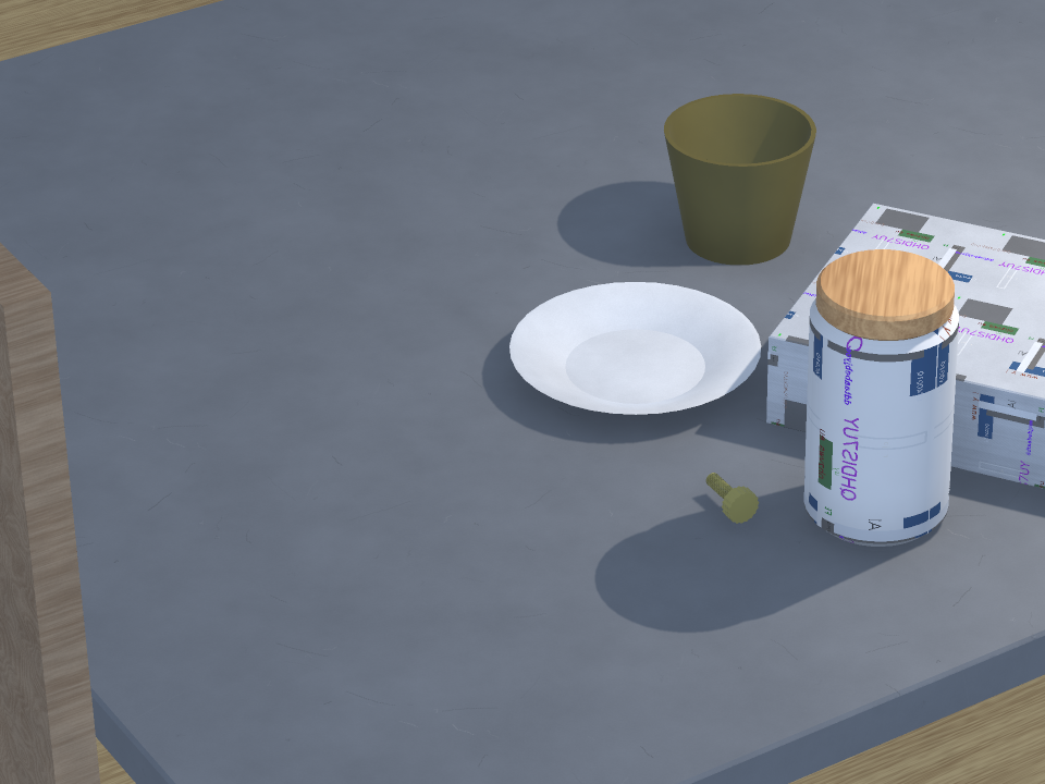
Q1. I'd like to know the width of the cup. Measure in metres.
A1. It's about 0.08 m across.

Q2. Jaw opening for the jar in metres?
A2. My estimate is 0.08 m.

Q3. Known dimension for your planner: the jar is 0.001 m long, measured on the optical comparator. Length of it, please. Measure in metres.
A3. About 0.16 m, going by the photo. Is 0.001 m a typo?

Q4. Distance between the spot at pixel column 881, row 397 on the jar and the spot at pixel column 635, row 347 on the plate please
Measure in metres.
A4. Around 0.26 m, point to point.

